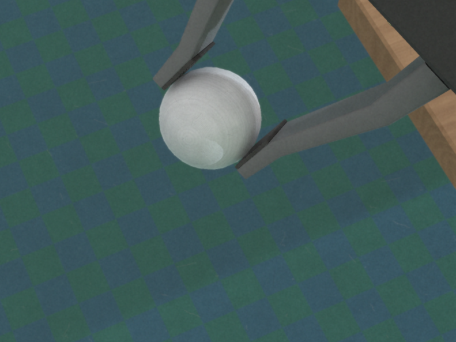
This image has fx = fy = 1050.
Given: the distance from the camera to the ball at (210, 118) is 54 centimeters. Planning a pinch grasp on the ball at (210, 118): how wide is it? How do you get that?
Distance ≈ 54.0 cm (from the question)
Endpoints: (162, 102), (258, 134)
Apparent size = √((258 - 162)² + (134 - 102)²) = 101 px
Physical size = distance × apparent size / focal length = 54.0 × 101 / 1050 = 5.2 cm
